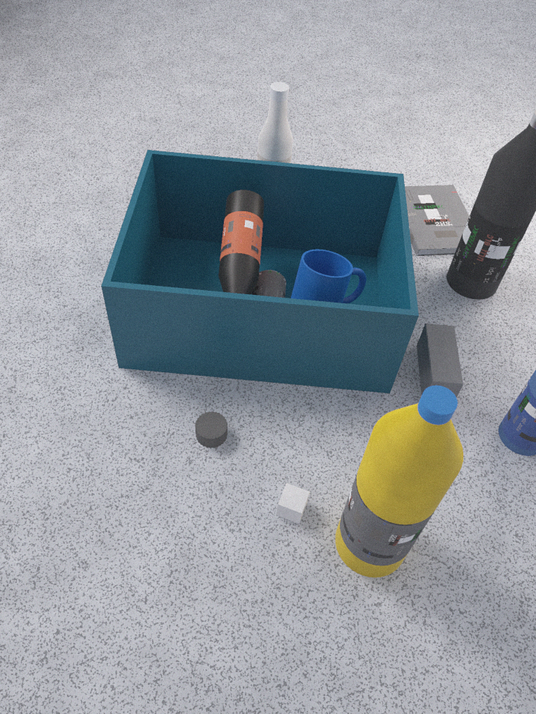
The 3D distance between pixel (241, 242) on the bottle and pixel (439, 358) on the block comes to 332 mm.
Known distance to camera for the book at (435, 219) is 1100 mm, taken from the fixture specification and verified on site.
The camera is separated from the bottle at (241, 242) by 876 mm.
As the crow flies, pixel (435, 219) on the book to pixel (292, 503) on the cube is 618 mm.
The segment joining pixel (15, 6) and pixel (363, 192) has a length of 1168 mm.
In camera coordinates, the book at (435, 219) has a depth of 1100 mm.
